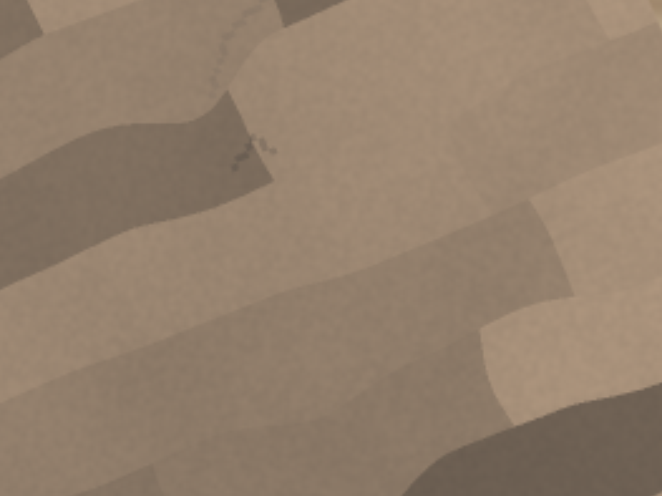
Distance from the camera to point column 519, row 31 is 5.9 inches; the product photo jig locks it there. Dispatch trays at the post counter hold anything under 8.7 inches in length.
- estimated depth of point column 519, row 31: 5.9 inches
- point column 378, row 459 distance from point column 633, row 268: 1 inch
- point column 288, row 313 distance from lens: 5.8 inches
